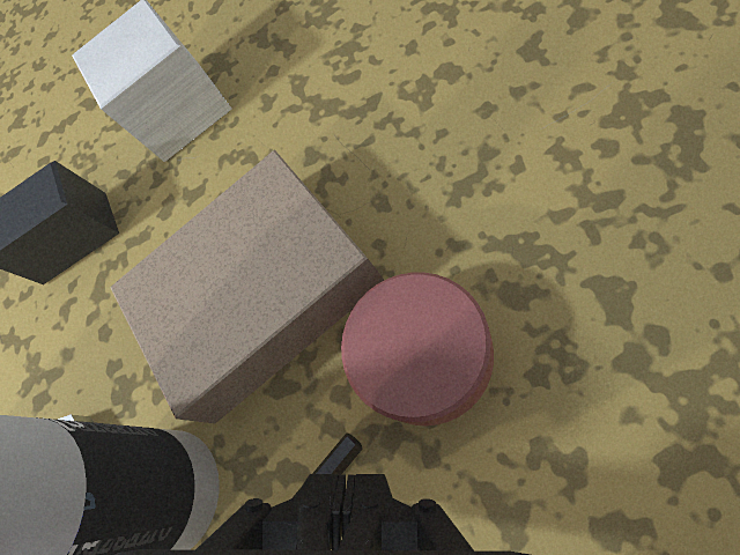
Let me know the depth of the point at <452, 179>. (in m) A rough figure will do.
Roughly 0.2 m
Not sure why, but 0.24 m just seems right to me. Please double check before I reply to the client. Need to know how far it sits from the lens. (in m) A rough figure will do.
Roughly 0.2 m
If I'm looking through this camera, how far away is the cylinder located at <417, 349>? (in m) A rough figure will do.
Roughly 0.15 m
